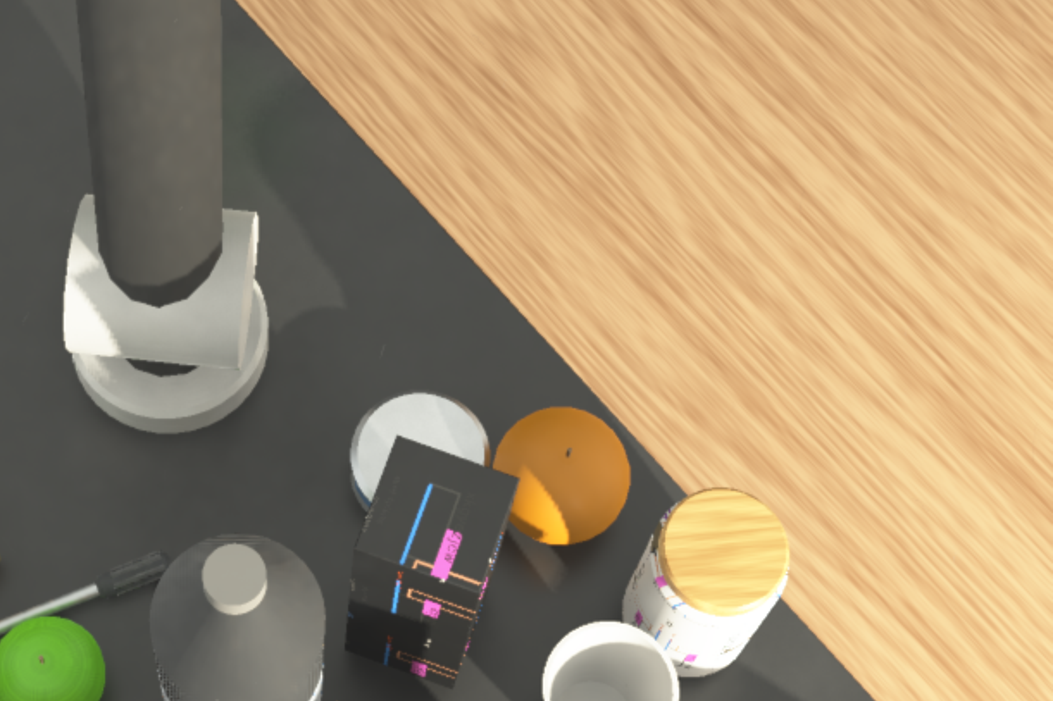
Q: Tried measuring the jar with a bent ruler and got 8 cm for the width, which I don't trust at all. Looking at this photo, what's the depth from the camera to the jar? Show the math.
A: True size ≈ 7.5 cm
Edge pixels: (651, 539), (763, 619)
Apparent size = √((763 − 651)² + (619 − 539)²) = 138 px
Focal length ≈ 2330 px
Distance = focal length × true size ÷ apparent size = 2330 × 7.5 ÷ 138 = 126.6 cm
